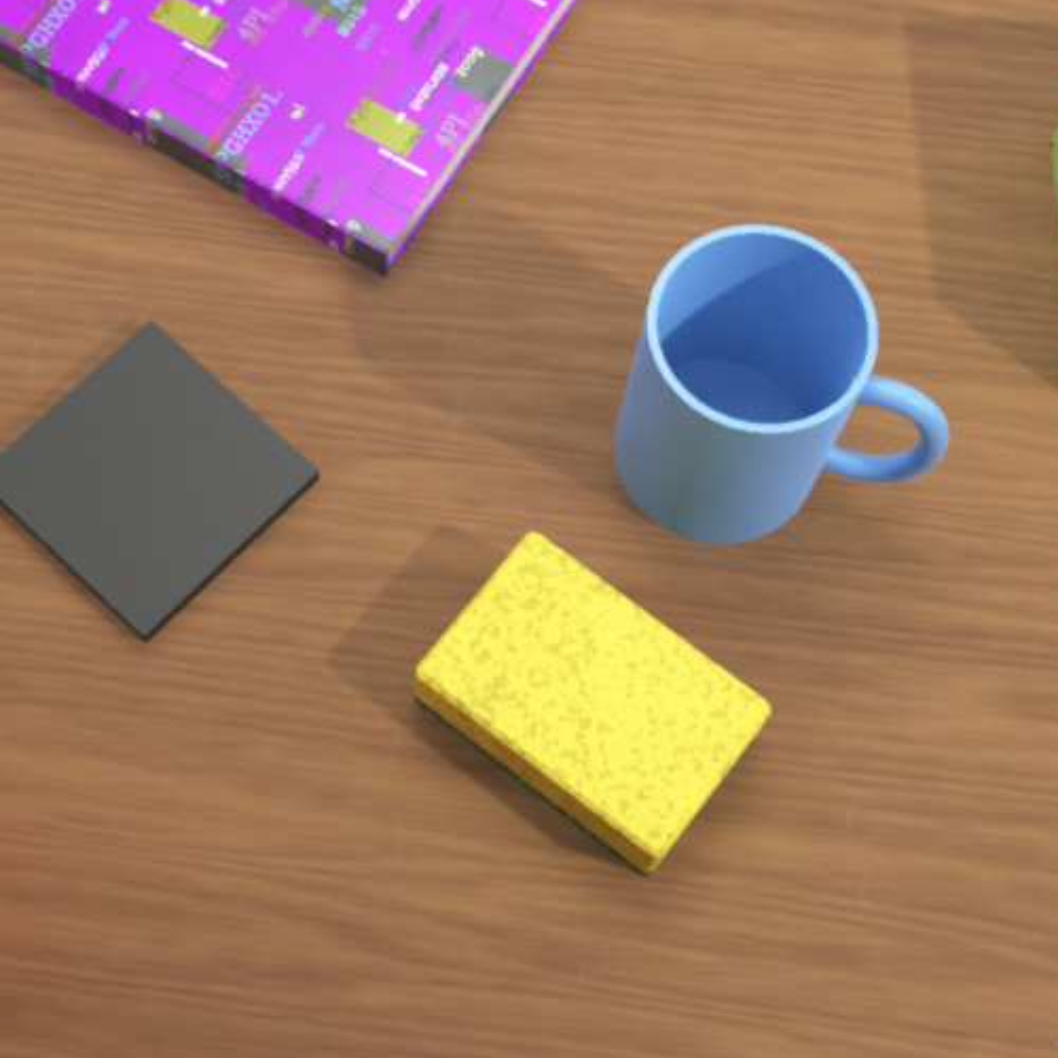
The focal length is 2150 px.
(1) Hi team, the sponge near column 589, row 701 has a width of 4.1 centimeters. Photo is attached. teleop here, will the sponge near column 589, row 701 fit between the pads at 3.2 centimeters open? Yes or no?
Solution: No.
